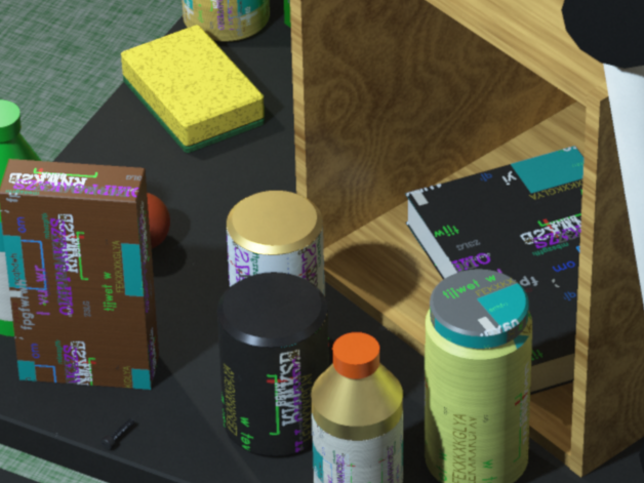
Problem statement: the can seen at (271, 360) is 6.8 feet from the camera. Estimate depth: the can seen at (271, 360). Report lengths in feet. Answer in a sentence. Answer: The depth is 6.8 feet.
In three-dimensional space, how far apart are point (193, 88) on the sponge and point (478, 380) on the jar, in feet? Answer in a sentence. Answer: I get 1.5 feet.
